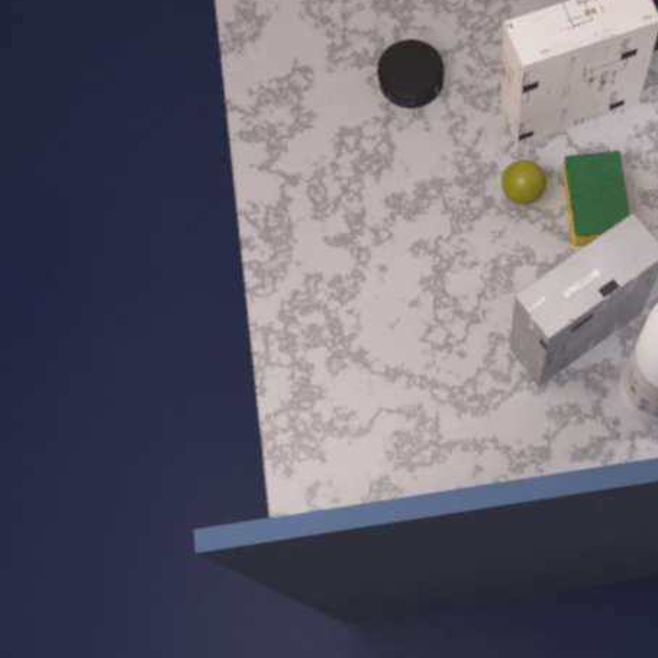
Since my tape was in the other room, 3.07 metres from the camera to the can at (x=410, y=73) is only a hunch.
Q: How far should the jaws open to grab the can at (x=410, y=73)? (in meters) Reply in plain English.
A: About 0.08 metres across.
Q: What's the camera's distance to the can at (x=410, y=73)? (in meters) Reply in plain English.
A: Looks like 1.47 metres.
